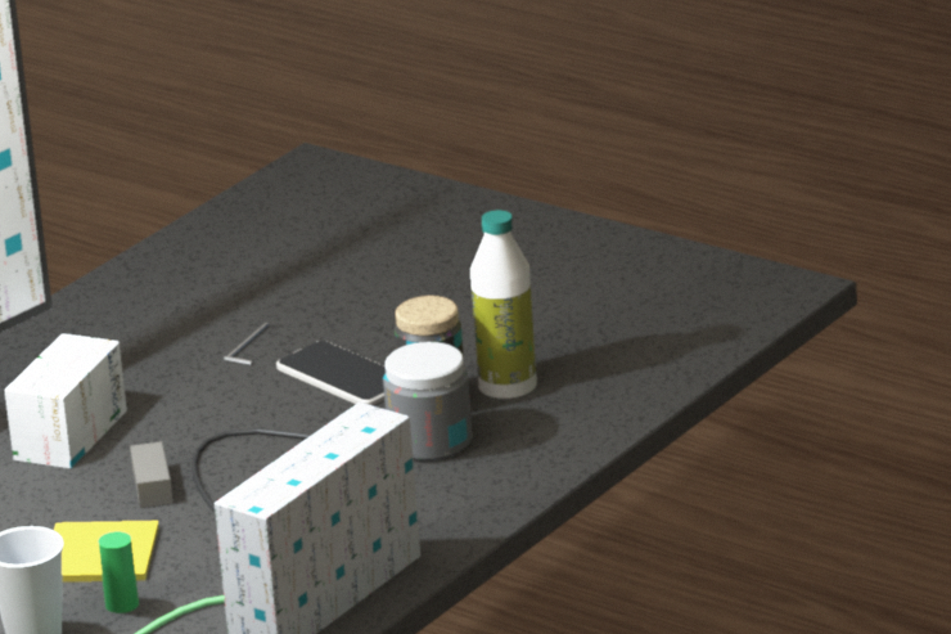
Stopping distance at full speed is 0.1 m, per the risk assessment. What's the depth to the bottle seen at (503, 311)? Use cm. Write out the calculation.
Actual span ≈ 5.8 cm
Opposite edges: (473, 306), (530, 302)
Span in the image = √((530 − 473)² + (306 − 302)²) = 57 px
Focal length ≈ 4340 px
Depth = focal length × actual span ÷ span in the image = 4340 × 5.8 ÷ 57 = 441.6 cm
